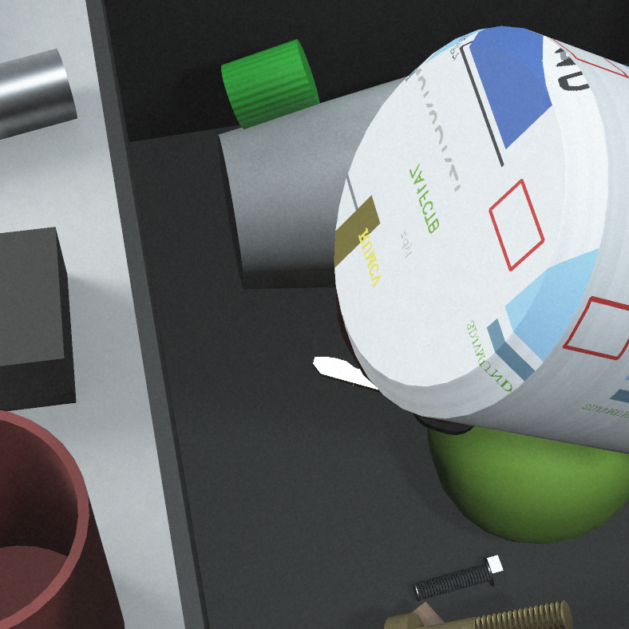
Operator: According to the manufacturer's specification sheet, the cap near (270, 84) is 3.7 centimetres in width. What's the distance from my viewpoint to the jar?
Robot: 49.1 centimetres
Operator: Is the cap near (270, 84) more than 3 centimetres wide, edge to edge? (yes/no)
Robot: yes
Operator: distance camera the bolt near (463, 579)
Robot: 76.8 centimetres
